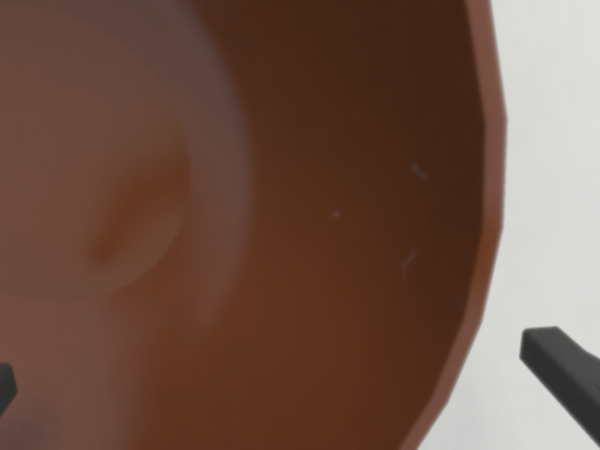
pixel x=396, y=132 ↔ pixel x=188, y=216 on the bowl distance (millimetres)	60
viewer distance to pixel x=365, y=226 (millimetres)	104
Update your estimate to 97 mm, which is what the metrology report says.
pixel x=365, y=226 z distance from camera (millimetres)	97
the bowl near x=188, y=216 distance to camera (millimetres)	118
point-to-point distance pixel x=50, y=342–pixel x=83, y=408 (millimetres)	19
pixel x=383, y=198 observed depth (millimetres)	92
